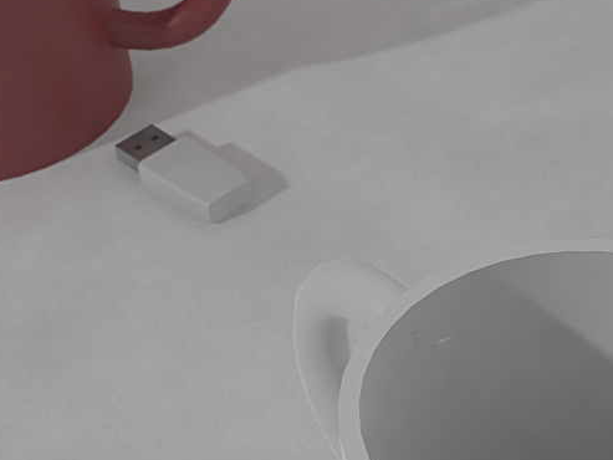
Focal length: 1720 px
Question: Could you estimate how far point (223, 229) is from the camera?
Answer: Roughly 40.3 centimeters

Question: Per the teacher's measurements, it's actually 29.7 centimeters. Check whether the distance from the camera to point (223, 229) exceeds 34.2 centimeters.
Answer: No

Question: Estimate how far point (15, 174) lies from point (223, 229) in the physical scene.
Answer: Roughly 4.3 centimeters

